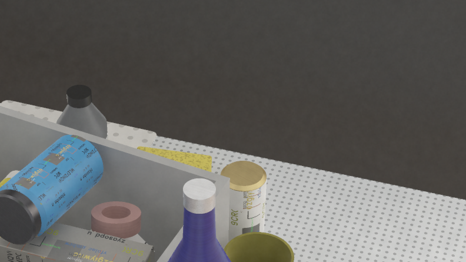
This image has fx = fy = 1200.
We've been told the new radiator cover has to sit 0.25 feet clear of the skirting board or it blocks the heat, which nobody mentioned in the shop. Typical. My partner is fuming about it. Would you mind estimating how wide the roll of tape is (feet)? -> 0.2 feet
